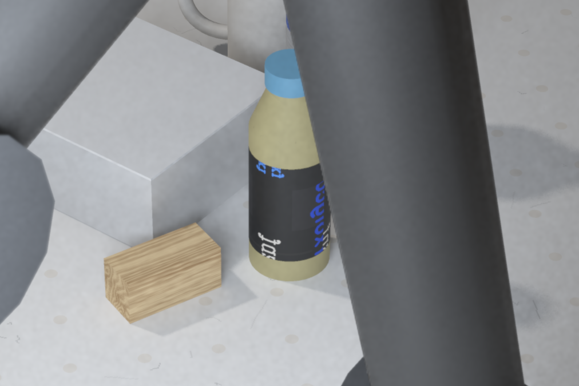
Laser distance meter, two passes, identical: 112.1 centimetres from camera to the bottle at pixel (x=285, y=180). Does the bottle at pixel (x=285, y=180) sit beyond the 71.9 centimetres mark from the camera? Yes.
